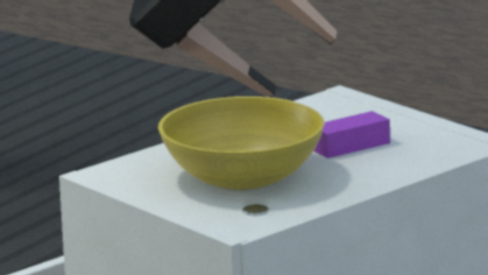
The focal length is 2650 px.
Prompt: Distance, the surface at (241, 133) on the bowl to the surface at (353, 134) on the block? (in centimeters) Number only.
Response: 9

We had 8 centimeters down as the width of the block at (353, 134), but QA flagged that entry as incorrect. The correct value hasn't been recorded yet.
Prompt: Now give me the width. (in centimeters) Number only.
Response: 3

